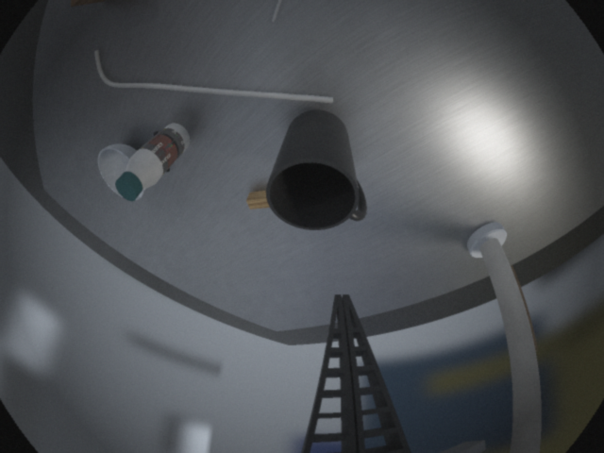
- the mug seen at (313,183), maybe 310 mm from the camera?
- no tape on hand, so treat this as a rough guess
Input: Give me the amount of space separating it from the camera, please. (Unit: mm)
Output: About 228 mm.
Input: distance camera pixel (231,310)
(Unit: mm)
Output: About 734 mm.
